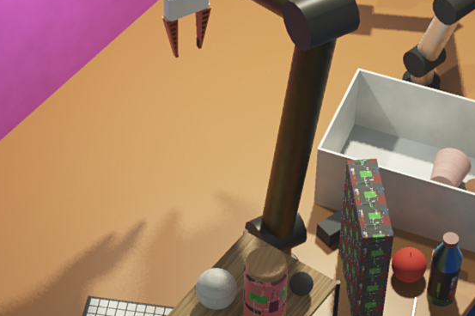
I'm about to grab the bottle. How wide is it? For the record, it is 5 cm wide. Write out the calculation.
Actual size = 5.0 cm (from the question)
No estimate is needed, so the answer is 5.0 cm.
